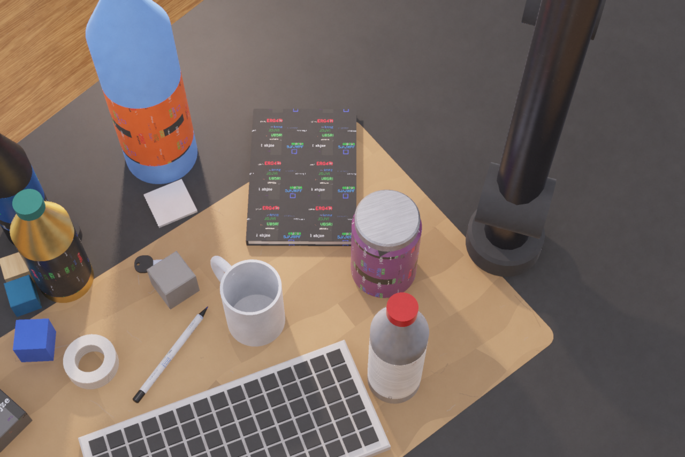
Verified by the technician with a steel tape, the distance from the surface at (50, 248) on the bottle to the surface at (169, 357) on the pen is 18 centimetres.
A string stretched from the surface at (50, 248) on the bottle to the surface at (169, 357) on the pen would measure 18 centimetres.
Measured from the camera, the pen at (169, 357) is 117.3 centimetres away.
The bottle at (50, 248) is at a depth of 110.8 centimetres.
